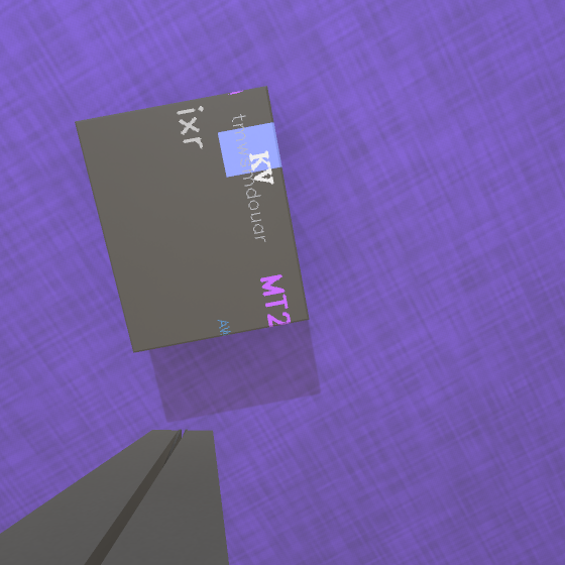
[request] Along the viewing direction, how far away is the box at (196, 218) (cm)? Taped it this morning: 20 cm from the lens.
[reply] 20 cm
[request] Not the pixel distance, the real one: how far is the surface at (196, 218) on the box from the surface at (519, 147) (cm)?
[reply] 18.1 cm
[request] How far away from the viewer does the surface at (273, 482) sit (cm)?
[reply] 26.1 cm
